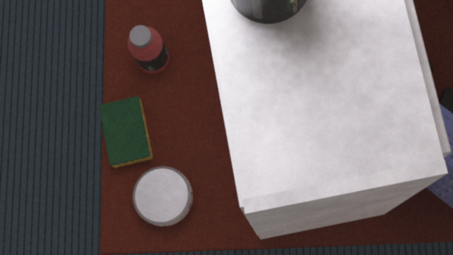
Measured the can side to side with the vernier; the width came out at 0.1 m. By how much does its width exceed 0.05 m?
It works out to 0.05 m.
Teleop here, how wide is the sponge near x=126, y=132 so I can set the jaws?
0.07 m wide.
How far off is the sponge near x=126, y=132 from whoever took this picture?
1.44 m.
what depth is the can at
The camera is 1.4 m from the can.
